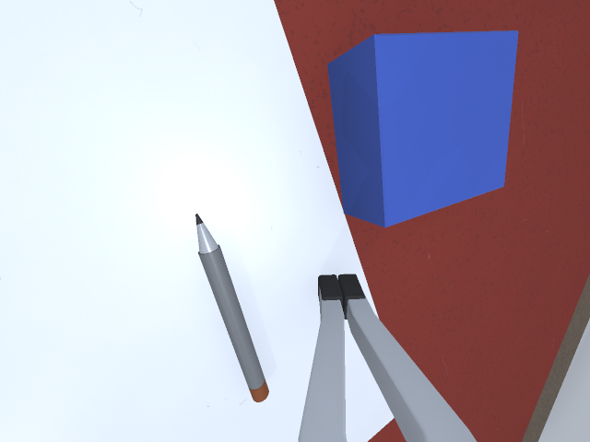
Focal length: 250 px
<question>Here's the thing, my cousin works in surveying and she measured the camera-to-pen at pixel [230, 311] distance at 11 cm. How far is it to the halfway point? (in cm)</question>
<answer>5.5</answer>
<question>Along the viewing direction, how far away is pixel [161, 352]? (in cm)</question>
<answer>11.1</answer>
